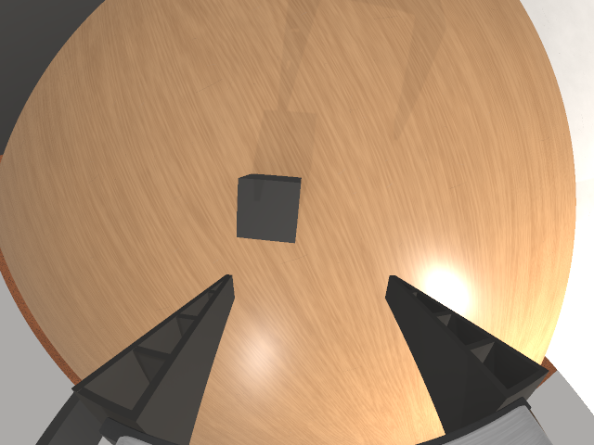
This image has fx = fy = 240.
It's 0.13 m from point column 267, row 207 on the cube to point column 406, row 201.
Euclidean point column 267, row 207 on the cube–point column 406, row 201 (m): 0.13
